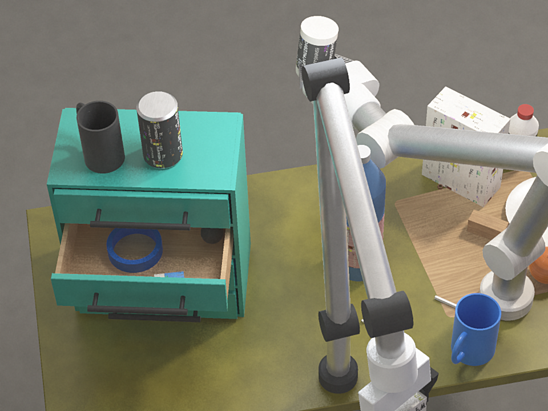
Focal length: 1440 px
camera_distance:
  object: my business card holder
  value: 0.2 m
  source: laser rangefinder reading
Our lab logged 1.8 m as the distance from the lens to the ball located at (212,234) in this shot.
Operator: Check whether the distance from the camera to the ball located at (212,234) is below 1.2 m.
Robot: No
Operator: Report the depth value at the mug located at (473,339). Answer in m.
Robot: Roughly 1.8 m
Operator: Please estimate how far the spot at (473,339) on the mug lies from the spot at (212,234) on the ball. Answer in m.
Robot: Roughly 0.4 m
